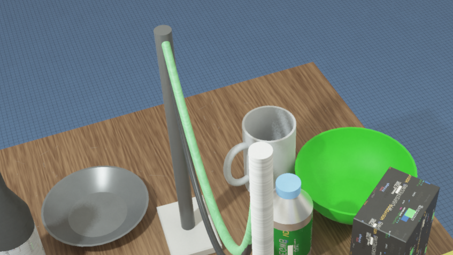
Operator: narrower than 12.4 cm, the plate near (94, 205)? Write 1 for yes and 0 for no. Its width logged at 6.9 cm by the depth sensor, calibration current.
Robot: 1
